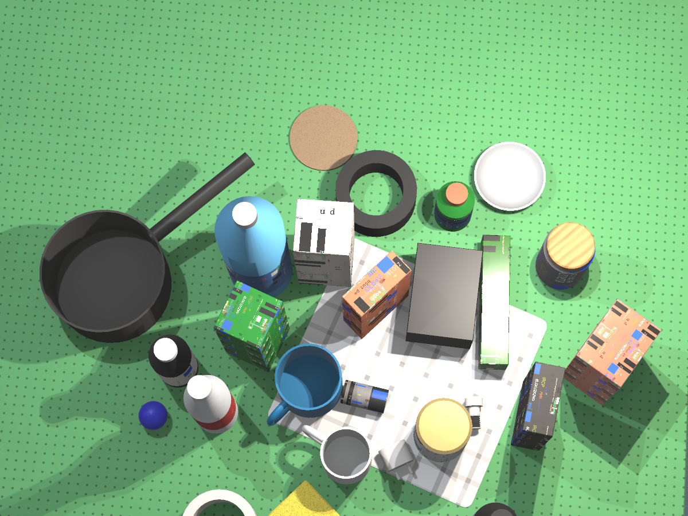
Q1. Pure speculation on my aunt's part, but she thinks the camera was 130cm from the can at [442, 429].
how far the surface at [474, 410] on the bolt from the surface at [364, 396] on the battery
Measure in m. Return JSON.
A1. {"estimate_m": 0.15}

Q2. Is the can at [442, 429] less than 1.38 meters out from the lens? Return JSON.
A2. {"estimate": false}

